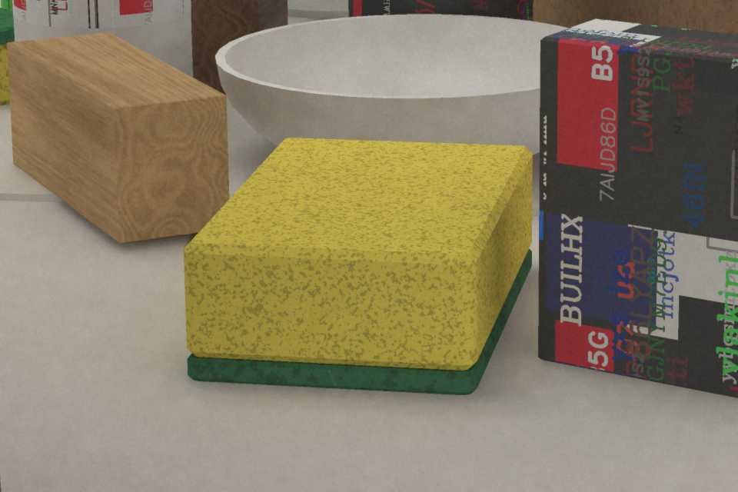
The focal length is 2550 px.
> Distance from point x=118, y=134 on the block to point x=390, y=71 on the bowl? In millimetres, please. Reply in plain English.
Estimated: 168 mm.
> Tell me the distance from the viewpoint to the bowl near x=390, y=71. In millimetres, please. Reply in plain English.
That's 874 mm.
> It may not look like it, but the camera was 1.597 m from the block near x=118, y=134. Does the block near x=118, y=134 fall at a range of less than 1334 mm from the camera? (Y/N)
N
